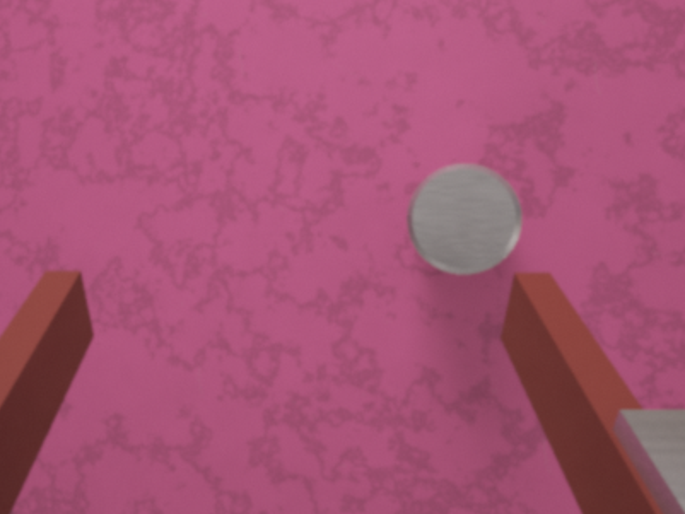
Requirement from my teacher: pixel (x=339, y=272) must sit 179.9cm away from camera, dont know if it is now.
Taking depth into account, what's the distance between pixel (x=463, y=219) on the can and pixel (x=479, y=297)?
Around 12.5cm.
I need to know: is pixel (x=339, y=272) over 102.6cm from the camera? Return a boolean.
False
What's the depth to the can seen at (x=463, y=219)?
40.4cm, roughly.
